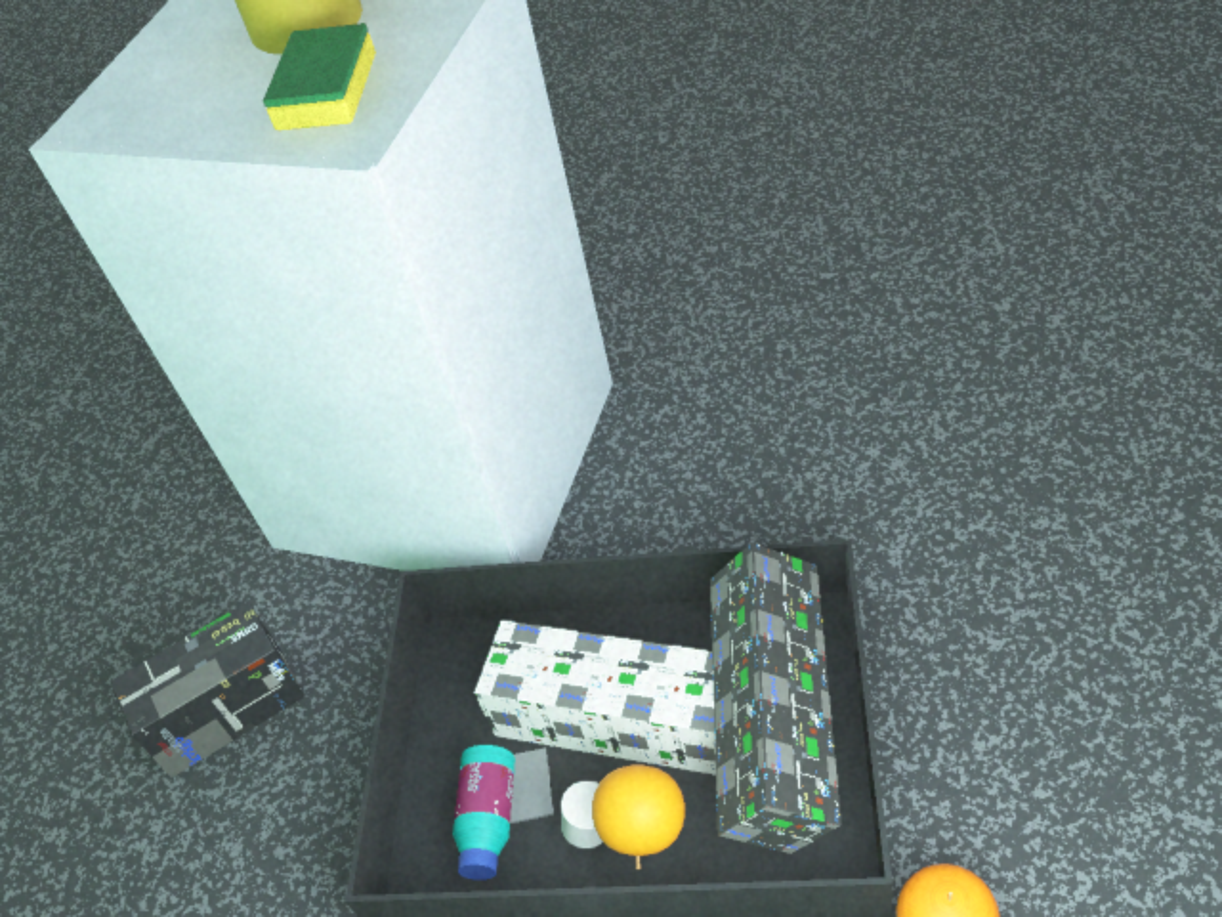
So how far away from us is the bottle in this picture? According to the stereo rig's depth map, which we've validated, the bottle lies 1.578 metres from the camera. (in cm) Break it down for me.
Distance = 157.8 cm (as stated)
There's nothing to calculate: the depth is 157.8 cm.
